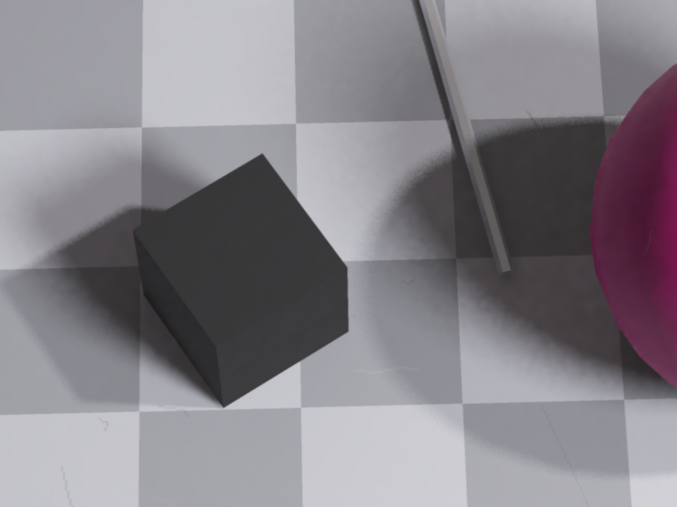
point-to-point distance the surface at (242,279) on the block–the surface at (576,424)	7.3 centimetres.
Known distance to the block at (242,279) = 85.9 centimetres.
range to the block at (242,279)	85.9 centimetres.
